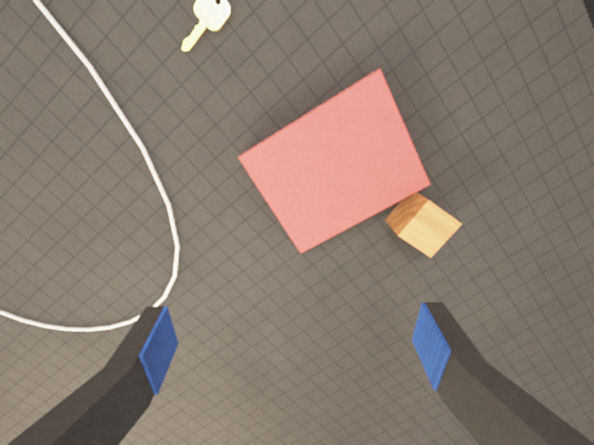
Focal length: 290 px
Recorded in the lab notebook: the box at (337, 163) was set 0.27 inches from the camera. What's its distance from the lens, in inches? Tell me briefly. About 8.4 inches, going by the photo. Is 0.27 inches a typo?
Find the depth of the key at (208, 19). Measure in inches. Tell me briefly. I'd estimate 7.7 inches.
